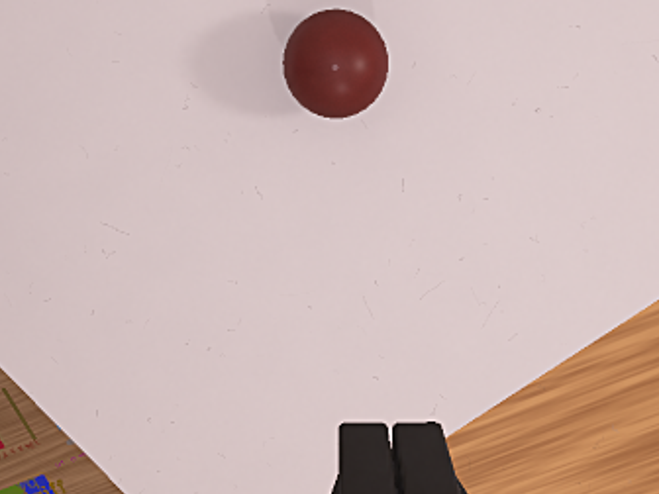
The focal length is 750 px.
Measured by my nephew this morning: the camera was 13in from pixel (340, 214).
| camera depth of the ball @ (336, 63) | 11in. |
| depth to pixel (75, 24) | 12in. |
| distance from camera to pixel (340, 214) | 13in. |
